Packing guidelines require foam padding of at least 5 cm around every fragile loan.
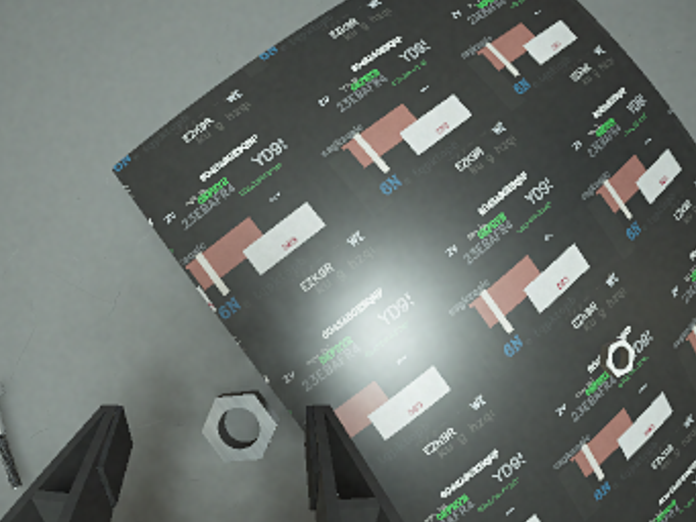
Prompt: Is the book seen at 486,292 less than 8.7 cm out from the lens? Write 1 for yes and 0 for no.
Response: 0

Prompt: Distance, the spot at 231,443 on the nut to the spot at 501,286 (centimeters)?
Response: approx. 9 cm

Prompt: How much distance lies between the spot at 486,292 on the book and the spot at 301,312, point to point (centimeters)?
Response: approx. 5.2 cm

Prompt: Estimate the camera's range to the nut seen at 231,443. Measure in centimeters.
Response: approx. 13.4 cm

